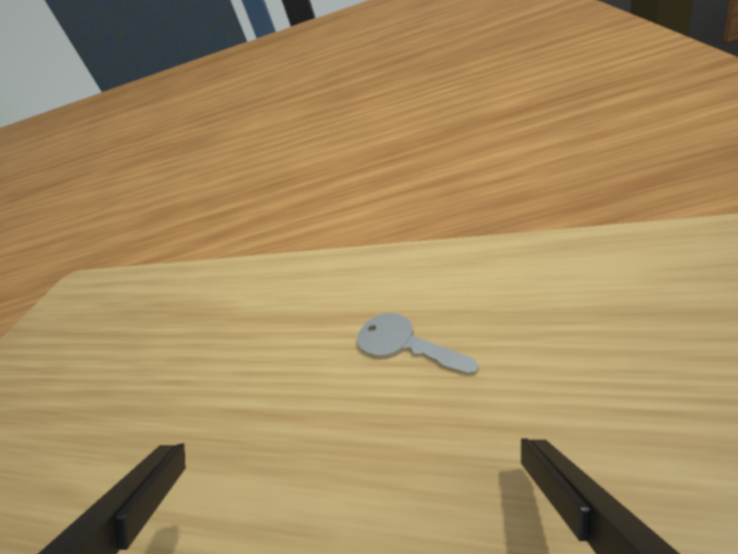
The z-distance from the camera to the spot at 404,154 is 13.8 in.
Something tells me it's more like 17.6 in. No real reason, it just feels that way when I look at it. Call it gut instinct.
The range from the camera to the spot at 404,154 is 13.8 in.
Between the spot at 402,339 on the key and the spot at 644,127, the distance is 8.1 in.
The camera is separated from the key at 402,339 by 8.1 in.
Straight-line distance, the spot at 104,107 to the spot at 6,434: 28.2 in.
